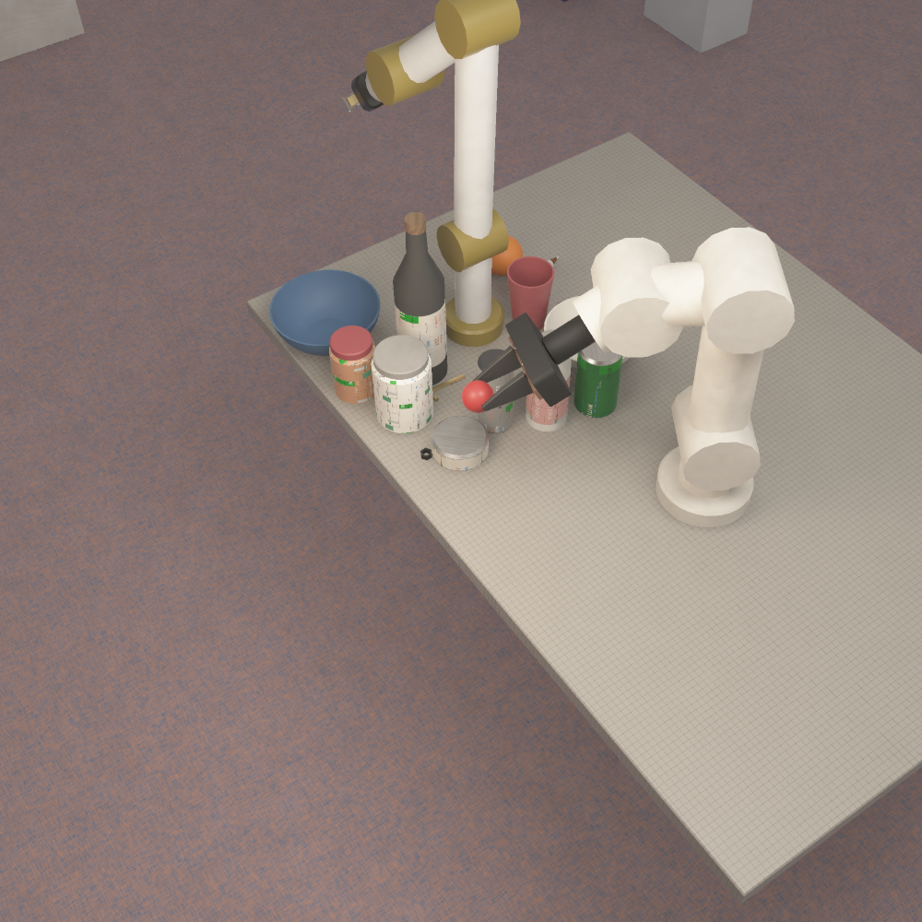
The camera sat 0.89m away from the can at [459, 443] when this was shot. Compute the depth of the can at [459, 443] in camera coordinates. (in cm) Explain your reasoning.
Distance = 89.0 cm (from the question)
Answer: 89.0 cm
